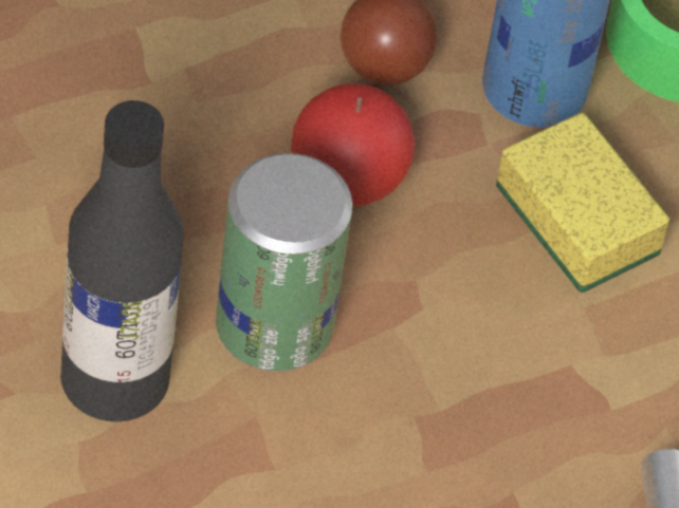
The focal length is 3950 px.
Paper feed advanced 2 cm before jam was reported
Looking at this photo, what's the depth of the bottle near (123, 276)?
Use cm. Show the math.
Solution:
Actual span ~ 5.9 cm
Edge pixels: (66, 257), (180, 265)
Span in the image = sqrt((180 - 66)**2 + (265 - 257)**2) = 114 px
Distance = focal length * actual span / span in the image = 3950 * 5.9 / 114 = 204.4 cm
